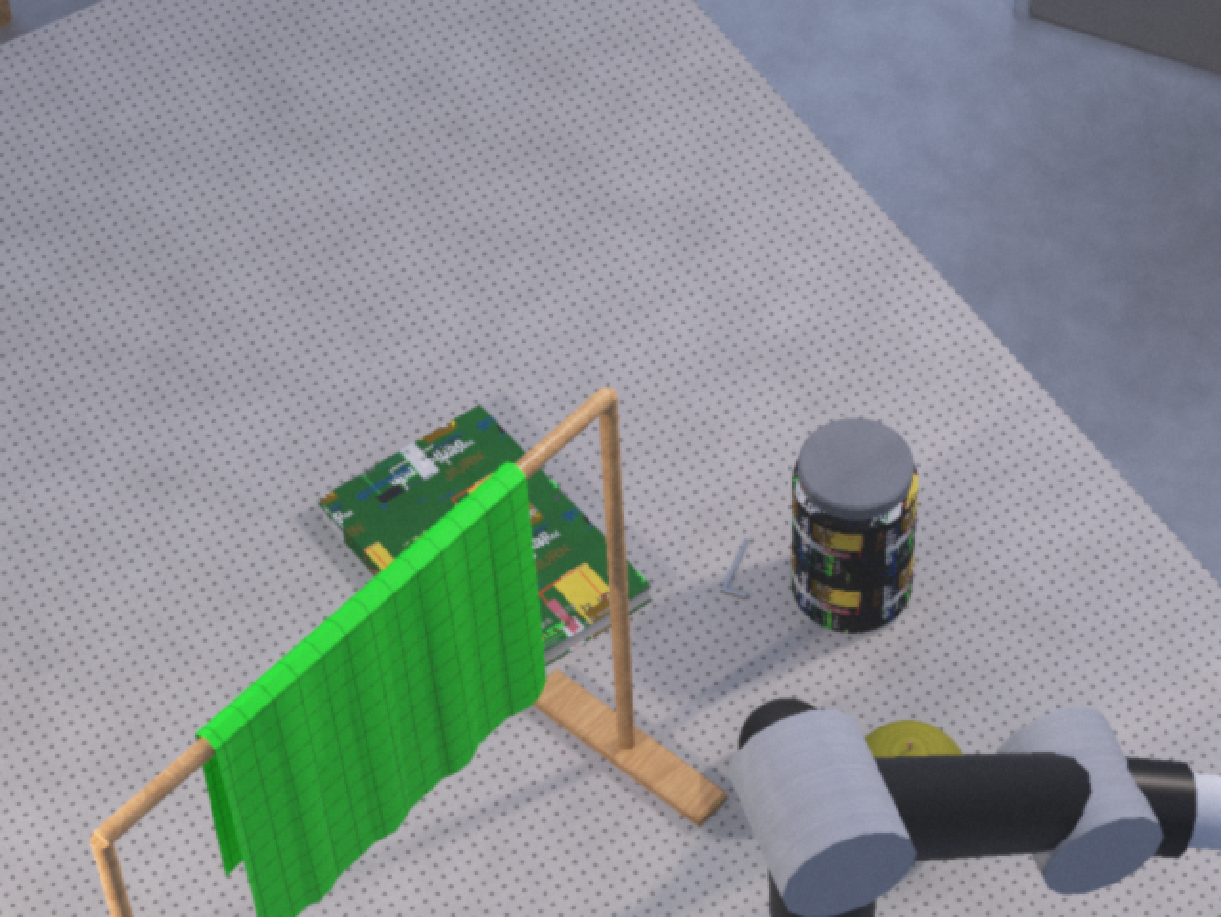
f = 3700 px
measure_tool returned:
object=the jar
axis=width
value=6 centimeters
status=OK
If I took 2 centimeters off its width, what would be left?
4 centimeters

